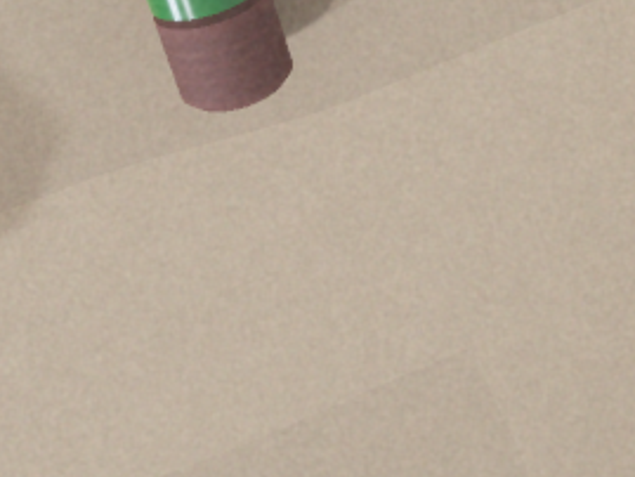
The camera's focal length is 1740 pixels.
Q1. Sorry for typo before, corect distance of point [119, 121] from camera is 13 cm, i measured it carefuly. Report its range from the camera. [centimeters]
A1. The answer is 13 cm.

